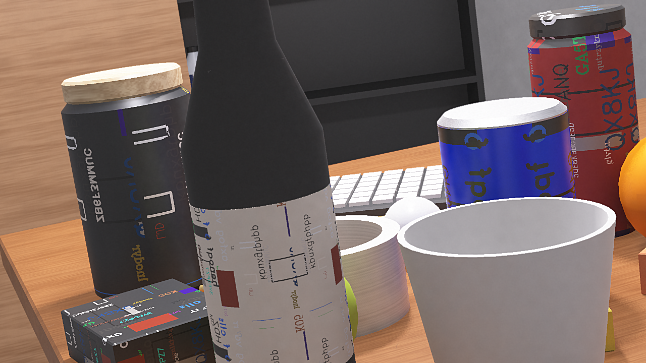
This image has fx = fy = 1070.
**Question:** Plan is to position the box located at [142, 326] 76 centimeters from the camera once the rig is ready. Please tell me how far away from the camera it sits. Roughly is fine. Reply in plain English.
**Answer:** The range from the camera to the box located at [142, 326] is 57 centimeters.

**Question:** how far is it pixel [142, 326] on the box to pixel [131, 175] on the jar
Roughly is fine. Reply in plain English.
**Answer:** The segment joining pixel [142, 326] on the box and pixel [131, 175] on the jar has a length of 14 centimeters.

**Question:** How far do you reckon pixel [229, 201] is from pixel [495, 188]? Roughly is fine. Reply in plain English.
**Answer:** As the crow flies, pixel [229, 201] to pixel [495, 188] is 21 centimeters.

